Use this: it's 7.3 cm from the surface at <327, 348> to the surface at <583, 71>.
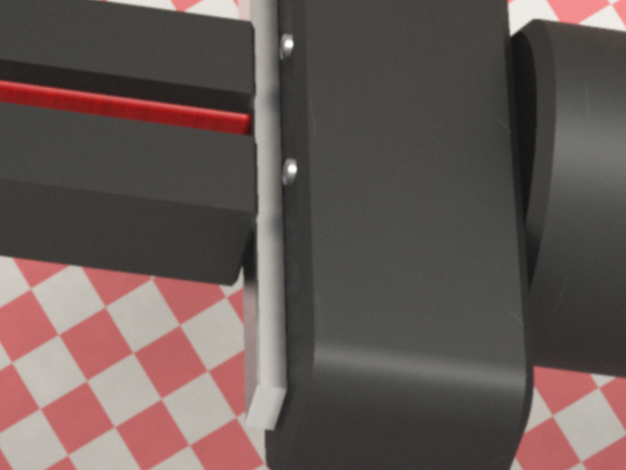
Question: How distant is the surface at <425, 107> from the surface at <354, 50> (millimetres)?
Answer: 17mm

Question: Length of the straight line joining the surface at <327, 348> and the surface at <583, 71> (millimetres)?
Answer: 73mm

